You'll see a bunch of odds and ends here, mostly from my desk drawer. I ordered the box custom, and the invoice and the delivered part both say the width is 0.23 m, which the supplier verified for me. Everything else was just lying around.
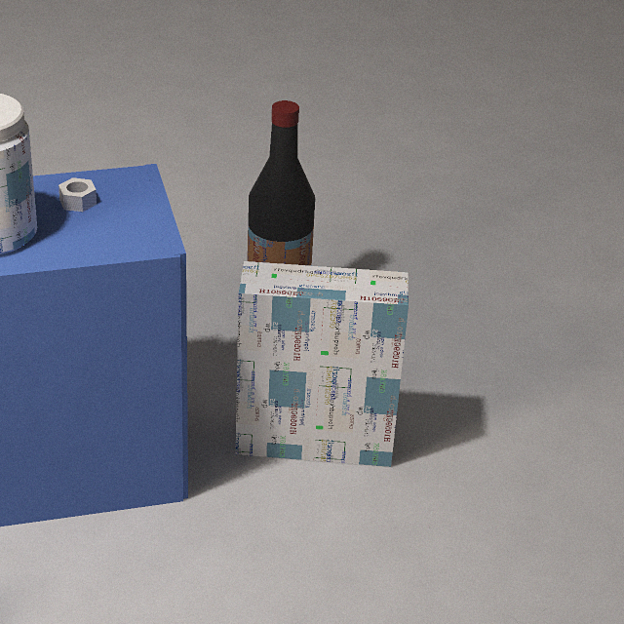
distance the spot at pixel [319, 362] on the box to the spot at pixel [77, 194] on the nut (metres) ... 0.42
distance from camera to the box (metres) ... 1.91
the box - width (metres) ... 0.23
